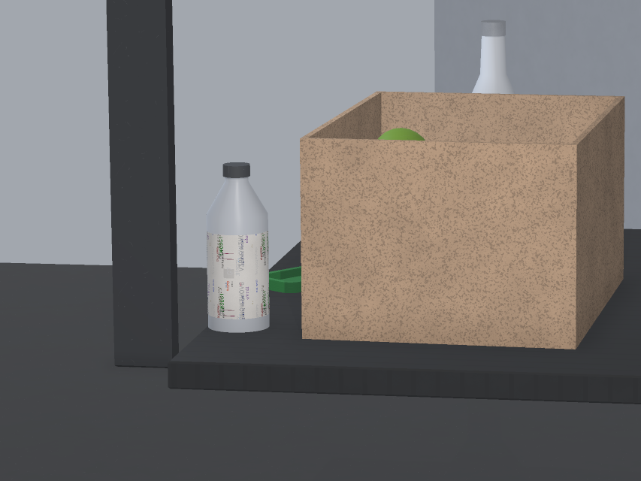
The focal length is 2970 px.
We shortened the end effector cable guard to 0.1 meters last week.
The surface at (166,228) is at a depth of 6.88 meters.
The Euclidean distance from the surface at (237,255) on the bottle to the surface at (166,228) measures 3.64 meters.
